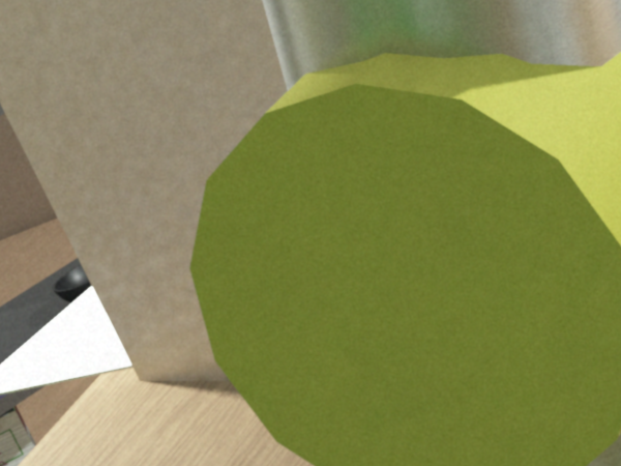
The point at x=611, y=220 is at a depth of 50cm.
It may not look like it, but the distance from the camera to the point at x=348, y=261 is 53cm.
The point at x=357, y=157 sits 52cm from the camera.
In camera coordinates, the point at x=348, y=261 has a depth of 53cm.
